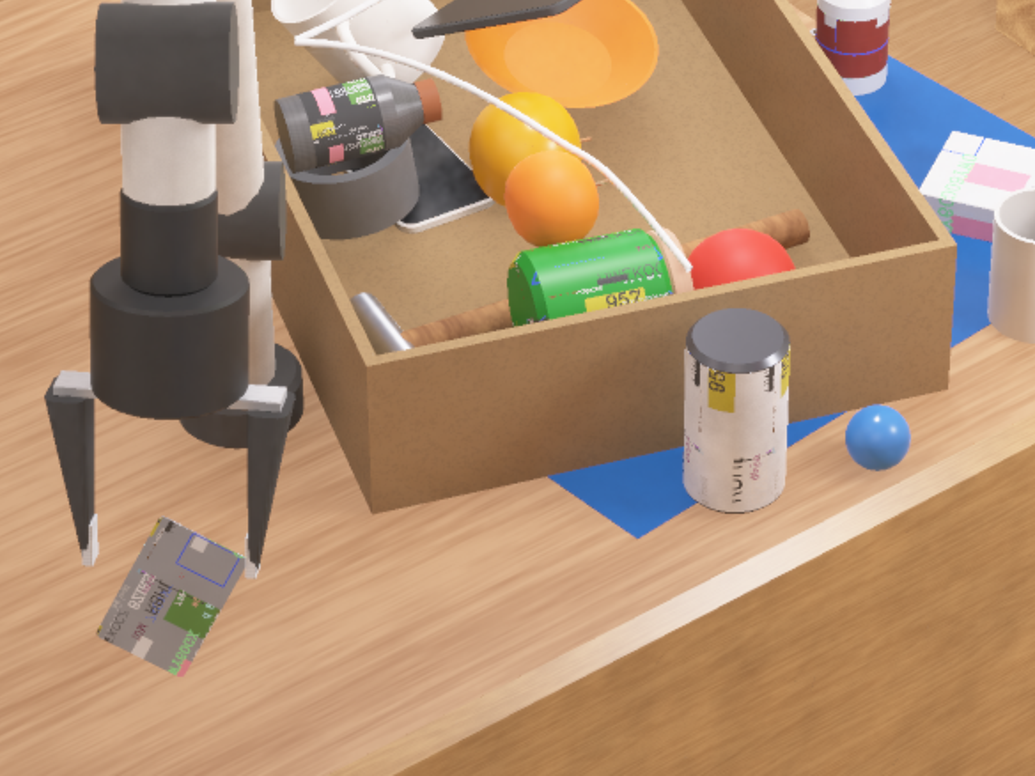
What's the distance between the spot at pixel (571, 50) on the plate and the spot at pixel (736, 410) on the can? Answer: About 0.49 m
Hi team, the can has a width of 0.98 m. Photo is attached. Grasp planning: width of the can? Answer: 0.98 m can't be right. It looks like about 0.06 m.
